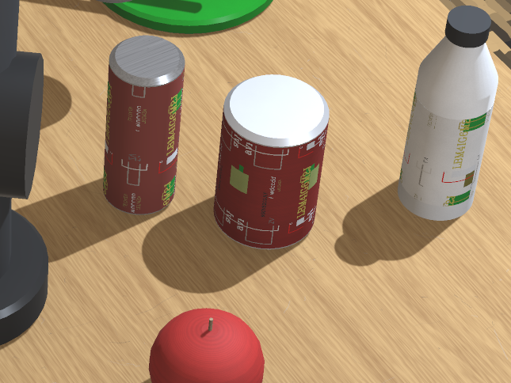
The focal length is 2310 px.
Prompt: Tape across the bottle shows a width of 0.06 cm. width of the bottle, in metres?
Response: It looks closer to 0.06 meters, so I'd double-check that 0.06 cm.

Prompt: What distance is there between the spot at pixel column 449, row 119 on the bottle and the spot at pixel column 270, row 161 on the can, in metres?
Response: Somewhere around 0.13 meters.

